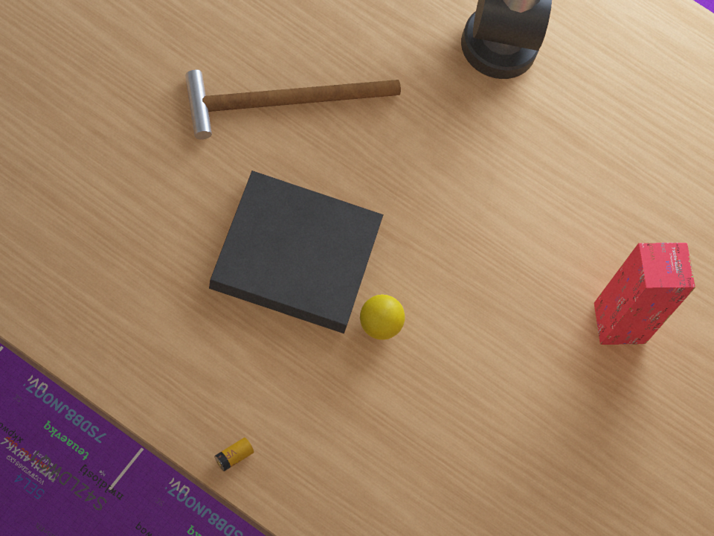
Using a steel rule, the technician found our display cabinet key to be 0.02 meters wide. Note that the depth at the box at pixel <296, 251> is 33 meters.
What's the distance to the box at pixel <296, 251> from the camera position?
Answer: It looks closer to 2.16 meters, so I'd double-check that 33 meters.
